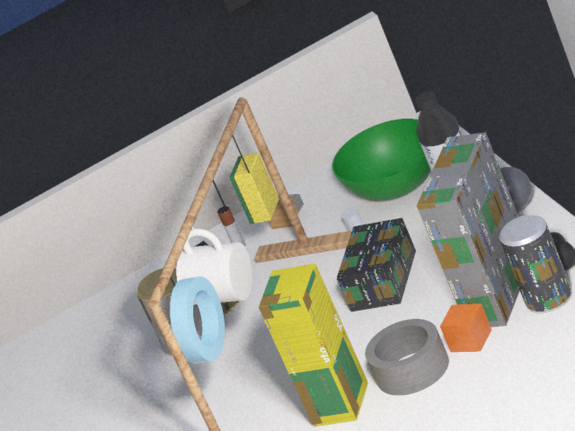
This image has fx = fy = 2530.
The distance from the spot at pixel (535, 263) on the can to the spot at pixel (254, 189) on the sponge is 0.47 metres.
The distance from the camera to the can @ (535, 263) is 3.37 metres.
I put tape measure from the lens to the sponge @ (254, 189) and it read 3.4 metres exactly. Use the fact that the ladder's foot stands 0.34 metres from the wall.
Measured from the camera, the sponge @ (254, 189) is 3.4 metres away.
